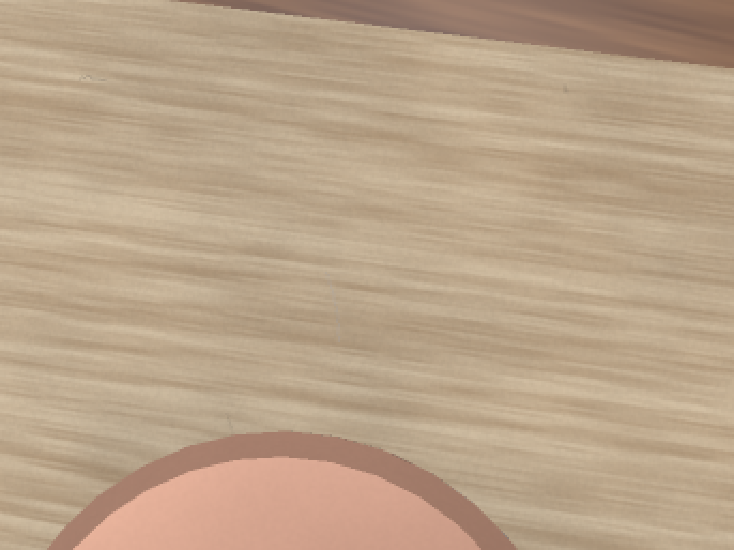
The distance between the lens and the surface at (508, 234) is 7.8 inches.
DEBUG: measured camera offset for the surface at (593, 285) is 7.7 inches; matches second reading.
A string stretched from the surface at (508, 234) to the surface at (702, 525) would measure 2.3 inches.
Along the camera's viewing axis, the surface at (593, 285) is 7.7 inches out.
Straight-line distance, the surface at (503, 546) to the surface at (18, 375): 3.7 inches.
